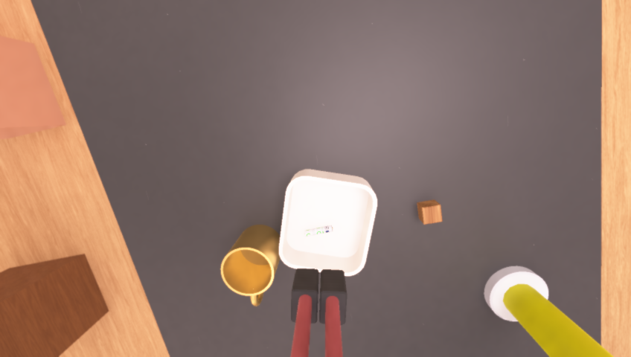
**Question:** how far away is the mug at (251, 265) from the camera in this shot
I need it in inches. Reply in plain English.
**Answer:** 18.5 in or so.

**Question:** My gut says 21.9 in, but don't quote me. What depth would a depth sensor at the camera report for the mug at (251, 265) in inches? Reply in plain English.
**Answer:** 18.5 in.

